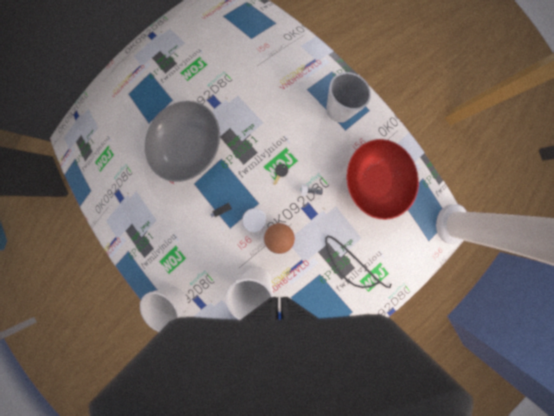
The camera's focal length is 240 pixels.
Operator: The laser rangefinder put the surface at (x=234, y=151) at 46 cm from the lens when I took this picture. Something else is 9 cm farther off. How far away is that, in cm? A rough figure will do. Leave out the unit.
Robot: 55
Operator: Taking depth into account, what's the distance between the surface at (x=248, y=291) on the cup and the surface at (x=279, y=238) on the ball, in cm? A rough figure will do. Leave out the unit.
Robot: 13
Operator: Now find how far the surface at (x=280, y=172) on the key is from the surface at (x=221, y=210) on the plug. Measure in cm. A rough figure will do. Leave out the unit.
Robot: 13
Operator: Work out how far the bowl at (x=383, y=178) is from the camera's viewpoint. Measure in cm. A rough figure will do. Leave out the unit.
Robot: 45
